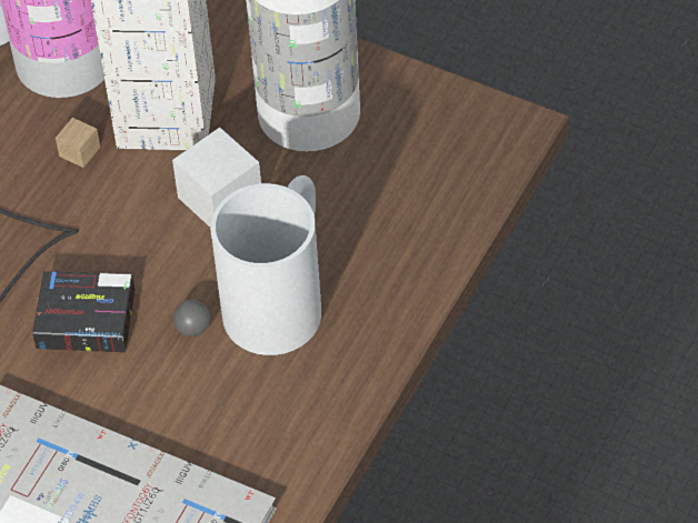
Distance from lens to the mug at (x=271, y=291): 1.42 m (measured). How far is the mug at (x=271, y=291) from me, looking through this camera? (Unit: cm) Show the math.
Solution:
Depth ≈ 142.0 cm (your figure)
There's nothing to calculate: the depth is 142.0 cm.
